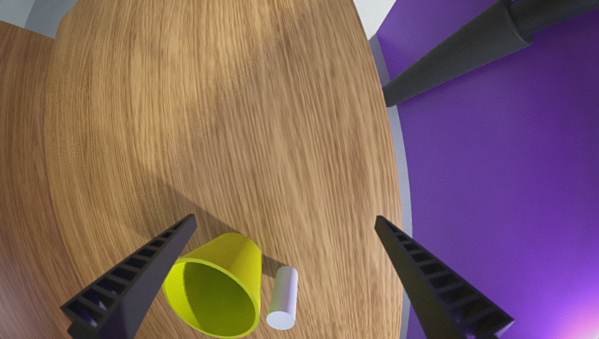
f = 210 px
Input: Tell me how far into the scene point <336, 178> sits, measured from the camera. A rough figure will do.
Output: The depth of point <336, 178> is 20 cm.
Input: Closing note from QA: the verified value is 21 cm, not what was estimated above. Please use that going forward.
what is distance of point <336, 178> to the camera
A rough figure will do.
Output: In camera coordinates, point <336, 178> has a depth of 21 cm.
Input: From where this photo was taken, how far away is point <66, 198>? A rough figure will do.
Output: The z-distance from the camera to point <66, 198> is 23 cm.
